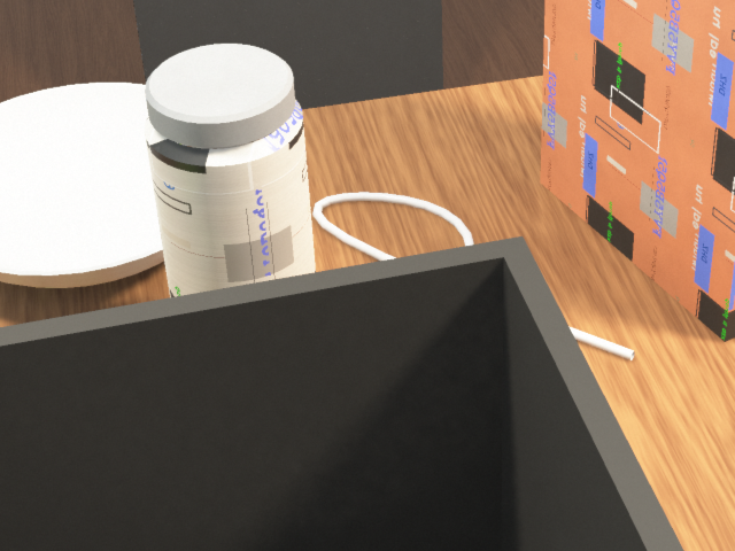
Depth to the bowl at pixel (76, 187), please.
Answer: approx. 84.5 cm
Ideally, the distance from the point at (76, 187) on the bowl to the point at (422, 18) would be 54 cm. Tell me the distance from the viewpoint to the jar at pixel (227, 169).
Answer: approx. 62.6 cm
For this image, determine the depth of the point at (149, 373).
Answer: approx. 50.7 cm
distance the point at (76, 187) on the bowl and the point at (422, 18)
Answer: approx. 116 cm
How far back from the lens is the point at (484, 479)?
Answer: approx. 57.1 cm
